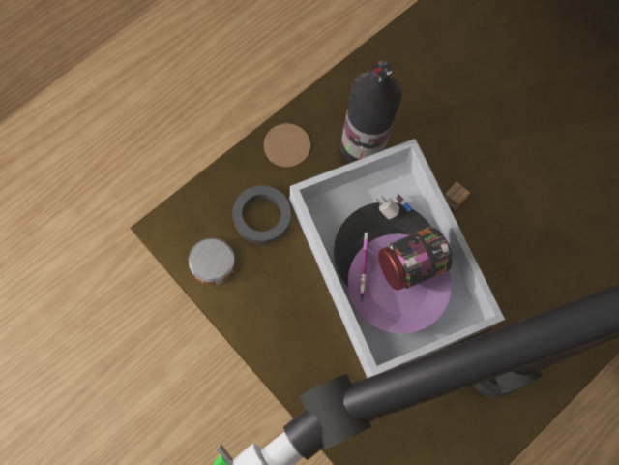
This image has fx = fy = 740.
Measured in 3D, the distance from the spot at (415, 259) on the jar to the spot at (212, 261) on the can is 37.7cm.
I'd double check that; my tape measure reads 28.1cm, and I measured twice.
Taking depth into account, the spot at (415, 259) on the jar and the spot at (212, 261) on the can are 28.1cm apart.
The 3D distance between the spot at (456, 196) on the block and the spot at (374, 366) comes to 28.2cm.
